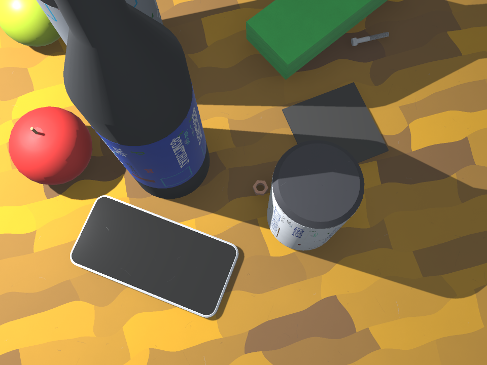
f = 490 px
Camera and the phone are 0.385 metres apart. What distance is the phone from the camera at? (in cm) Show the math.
Depth: about 38.5 cm (as stated)
So the depth is 38.5 cm.
